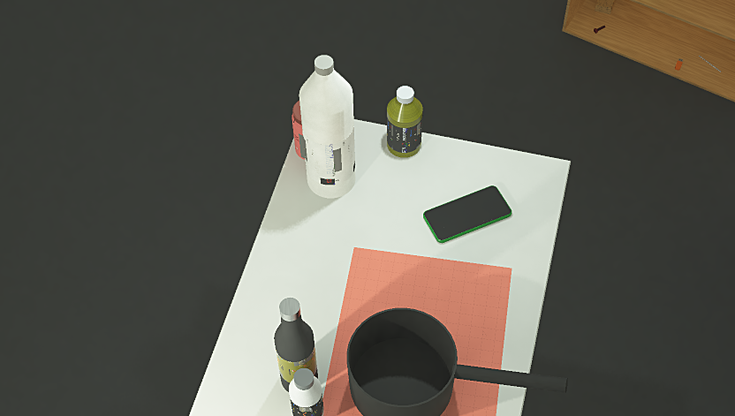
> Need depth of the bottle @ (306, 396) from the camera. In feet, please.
5.5
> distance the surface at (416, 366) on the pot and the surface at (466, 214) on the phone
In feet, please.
1
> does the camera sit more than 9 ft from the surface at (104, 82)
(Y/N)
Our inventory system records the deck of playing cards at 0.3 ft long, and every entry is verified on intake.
Y
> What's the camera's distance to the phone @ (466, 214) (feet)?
6.5
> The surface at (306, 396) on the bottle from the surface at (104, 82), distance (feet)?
6.2
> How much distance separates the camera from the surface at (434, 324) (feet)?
5.8
